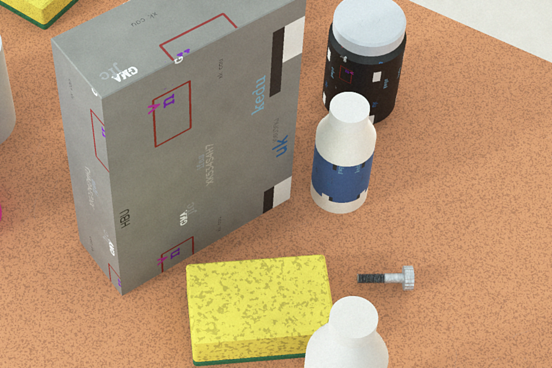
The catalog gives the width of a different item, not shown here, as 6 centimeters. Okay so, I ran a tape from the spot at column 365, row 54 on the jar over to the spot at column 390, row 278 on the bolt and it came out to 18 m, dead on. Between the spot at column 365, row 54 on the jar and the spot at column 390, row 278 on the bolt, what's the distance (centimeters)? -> Roughly 18 centimeters. The 18 m figure must have the wrong number or unit.
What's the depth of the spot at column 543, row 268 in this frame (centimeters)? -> 103 centimeters.
